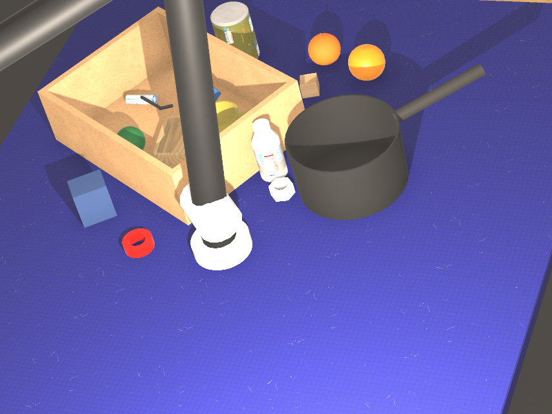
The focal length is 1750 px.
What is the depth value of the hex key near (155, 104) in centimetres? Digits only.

329

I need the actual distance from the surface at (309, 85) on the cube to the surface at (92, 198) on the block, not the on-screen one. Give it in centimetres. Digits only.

46

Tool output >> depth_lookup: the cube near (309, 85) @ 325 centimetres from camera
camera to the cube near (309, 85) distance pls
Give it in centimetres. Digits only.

325

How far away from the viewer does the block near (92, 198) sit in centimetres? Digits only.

310

